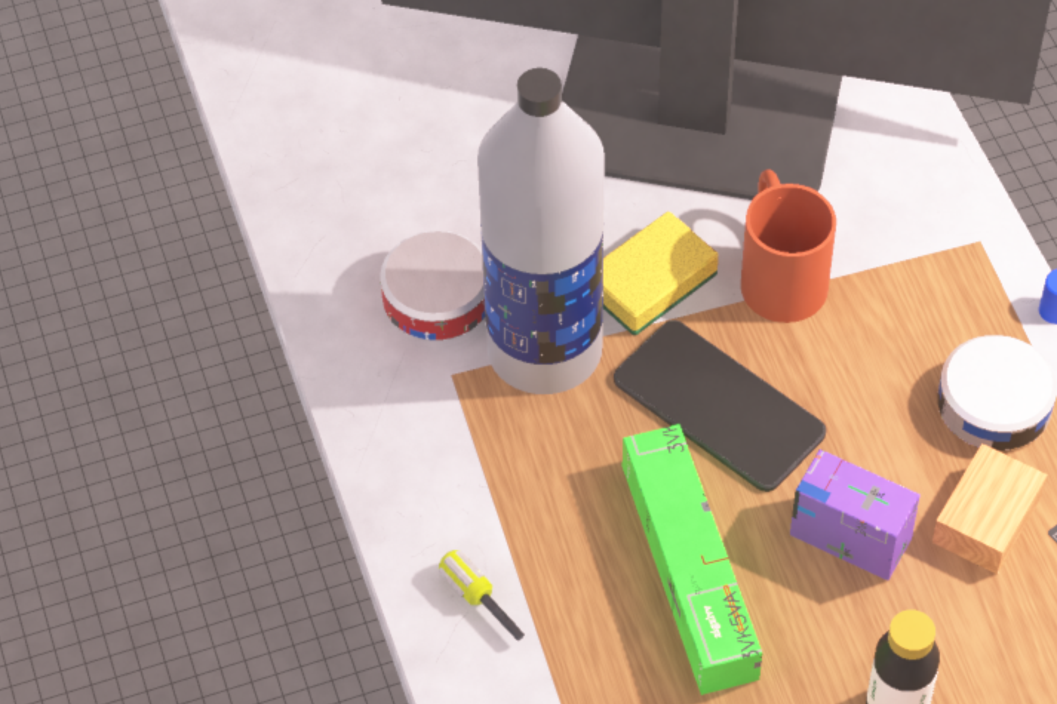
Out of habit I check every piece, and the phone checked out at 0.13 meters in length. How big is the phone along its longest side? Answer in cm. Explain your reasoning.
Real size ≈ 13.0 cm (as stated)
There's nothing to calculate: the length is 13.0 cm.
